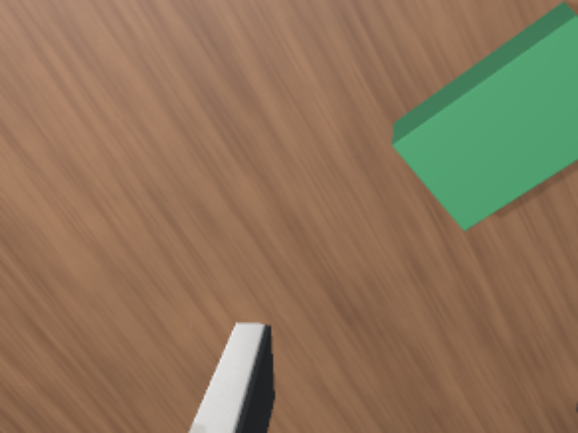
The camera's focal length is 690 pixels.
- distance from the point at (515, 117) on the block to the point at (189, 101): 16.6 centimetres
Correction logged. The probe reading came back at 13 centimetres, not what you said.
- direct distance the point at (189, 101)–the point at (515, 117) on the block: 13 centimetres
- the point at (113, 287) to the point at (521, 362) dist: 19.4 centimetres
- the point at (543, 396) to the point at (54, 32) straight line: 27.2 centimetres
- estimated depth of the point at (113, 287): 33.7 centimetres
